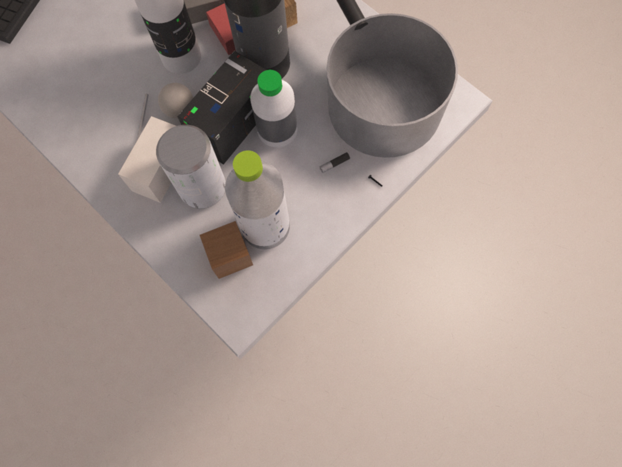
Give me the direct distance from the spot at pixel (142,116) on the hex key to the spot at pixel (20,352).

981 mm

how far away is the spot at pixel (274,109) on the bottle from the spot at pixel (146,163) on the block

182 mm

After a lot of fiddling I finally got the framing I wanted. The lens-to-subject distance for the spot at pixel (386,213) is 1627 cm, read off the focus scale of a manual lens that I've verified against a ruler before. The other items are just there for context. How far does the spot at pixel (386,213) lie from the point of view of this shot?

It looks closer to 1627 mm, so I'd double-check that 1627 cm.

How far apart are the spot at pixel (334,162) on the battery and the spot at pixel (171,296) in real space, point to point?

899 mm

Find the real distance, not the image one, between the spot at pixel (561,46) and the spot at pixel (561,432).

1126 mm

